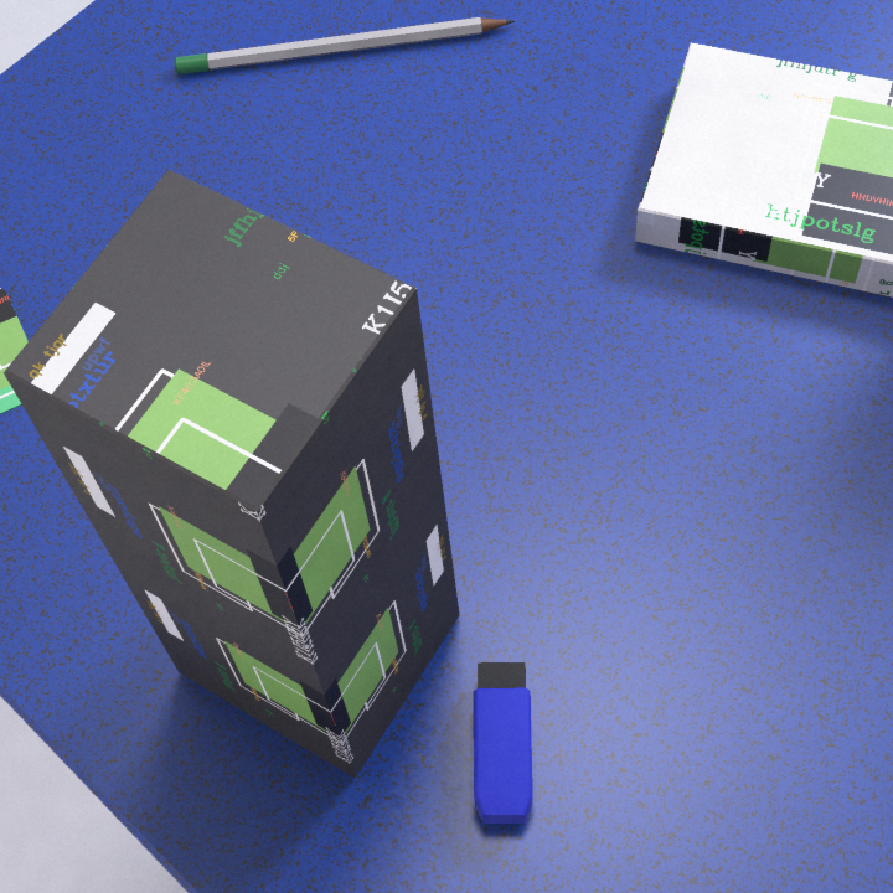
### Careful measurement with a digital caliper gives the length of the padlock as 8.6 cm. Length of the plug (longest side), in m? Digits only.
0.052

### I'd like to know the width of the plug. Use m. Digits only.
0.018

